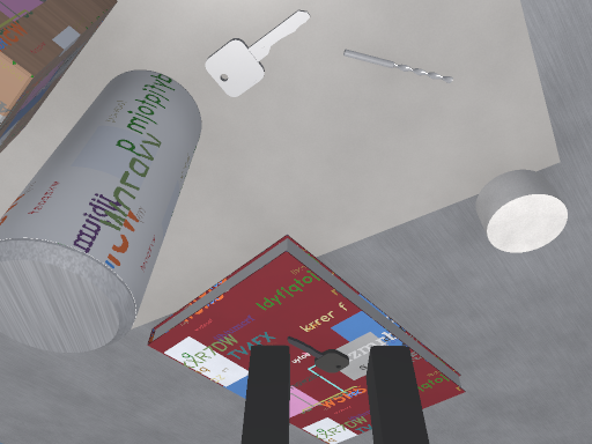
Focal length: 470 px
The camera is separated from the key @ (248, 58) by 229 mm.
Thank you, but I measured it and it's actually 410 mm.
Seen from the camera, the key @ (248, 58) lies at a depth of 410 mm.
